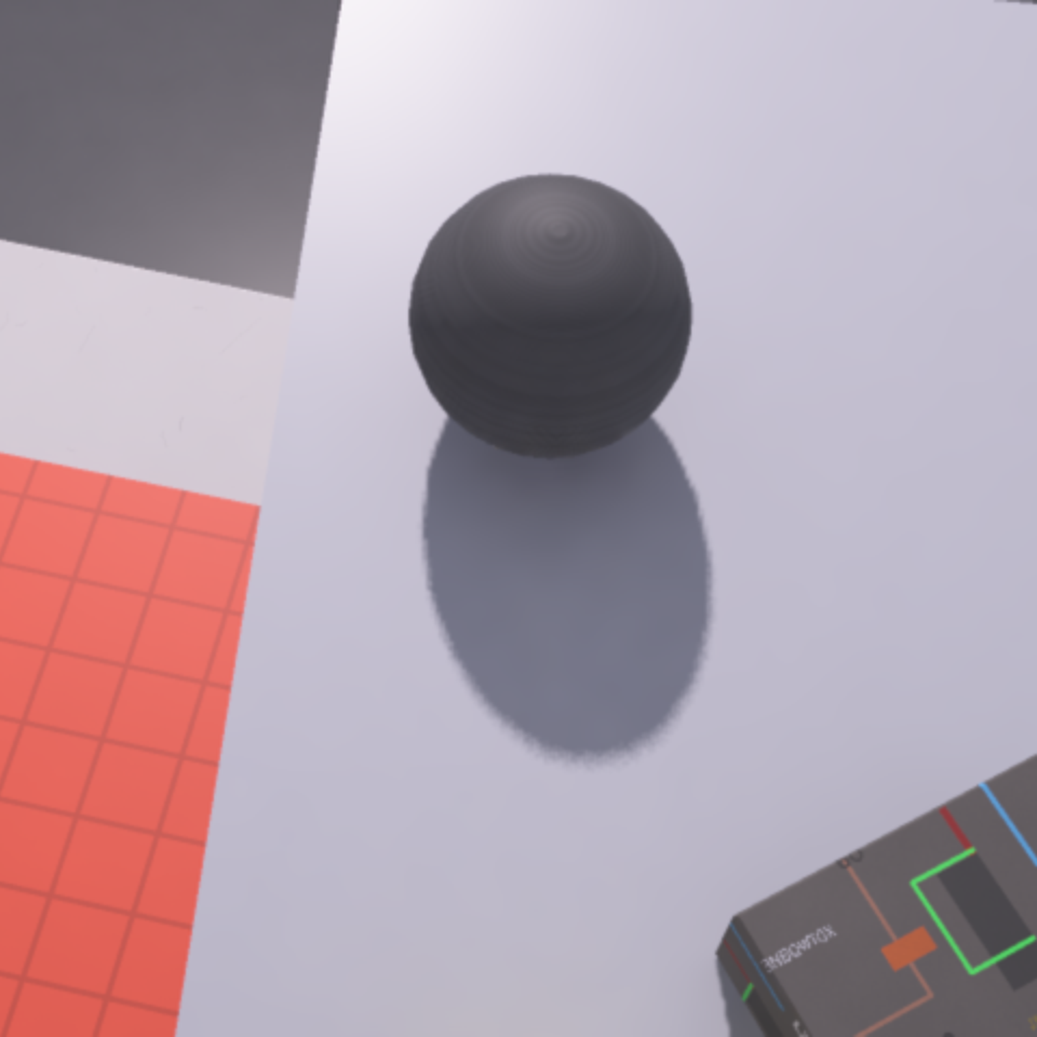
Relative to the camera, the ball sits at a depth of 0.43 metres.
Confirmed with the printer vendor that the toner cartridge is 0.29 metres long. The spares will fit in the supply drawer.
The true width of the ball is 0.06 metres.
